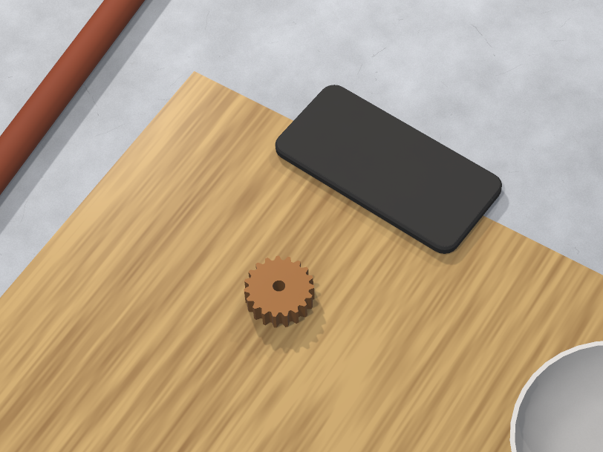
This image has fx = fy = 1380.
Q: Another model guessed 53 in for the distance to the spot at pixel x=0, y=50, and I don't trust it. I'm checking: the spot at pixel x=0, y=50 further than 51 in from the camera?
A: Nope
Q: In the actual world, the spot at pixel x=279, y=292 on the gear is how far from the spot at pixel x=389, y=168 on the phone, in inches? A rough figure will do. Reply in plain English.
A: That's roughly 5 in.
